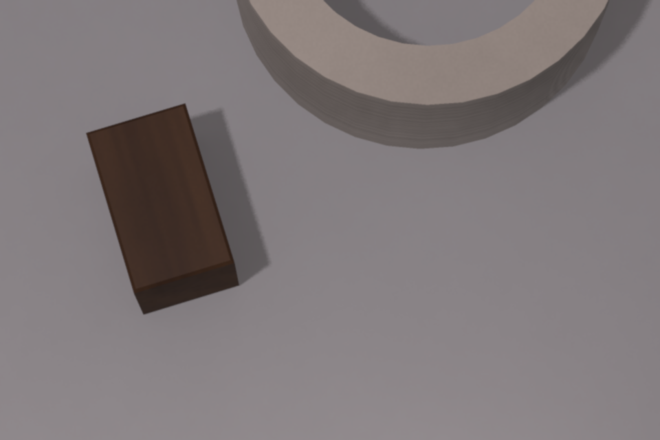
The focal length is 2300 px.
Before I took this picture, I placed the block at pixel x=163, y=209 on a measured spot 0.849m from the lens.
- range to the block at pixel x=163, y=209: 0.849m
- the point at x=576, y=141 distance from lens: 0.904m
